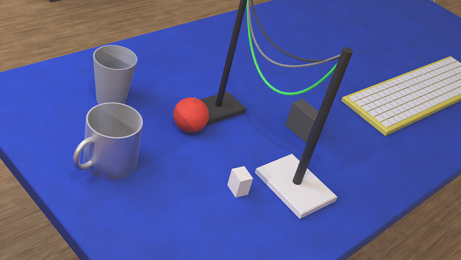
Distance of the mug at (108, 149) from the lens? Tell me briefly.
945 mm.
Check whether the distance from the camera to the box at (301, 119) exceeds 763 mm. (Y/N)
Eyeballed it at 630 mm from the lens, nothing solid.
Y
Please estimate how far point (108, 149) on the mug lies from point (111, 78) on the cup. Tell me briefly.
Around 180 mm, point to point.
